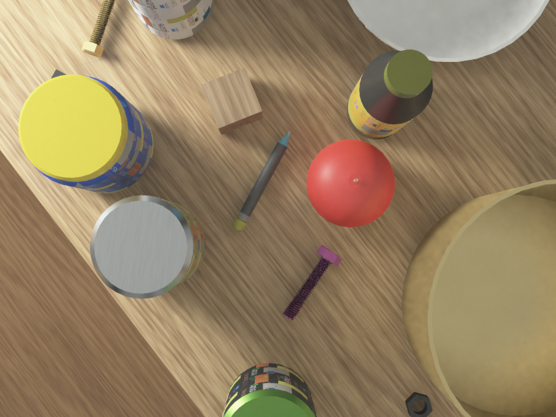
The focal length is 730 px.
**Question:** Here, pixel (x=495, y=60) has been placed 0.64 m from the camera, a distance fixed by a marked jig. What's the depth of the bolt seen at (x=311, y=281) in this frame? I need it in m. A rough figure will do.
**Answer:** It's 0.62 m away.

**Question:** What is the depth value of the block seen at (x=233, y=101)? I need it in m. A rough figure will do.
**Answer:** 0.6 m from the camera.

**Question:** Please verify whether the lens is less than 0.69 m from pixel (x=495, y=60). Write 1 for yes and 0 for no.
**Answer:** 1

